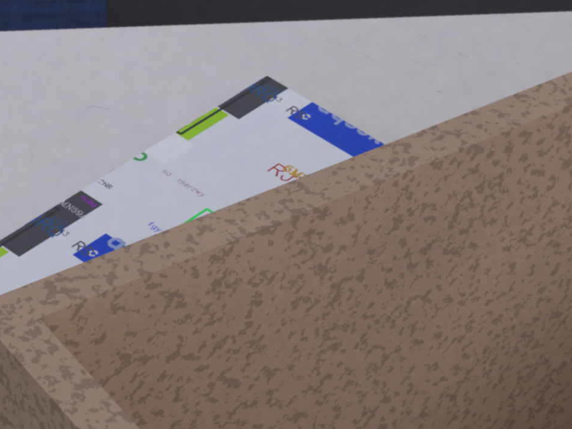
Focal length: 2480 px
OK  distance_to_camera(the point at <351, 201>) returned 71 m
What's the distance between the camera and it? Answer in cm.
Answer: That 71 m doesn't fit this picture. I'd estimate 71 centimetres.
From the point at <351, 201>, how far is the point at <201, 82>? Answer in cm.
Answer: 32.7 centimetres
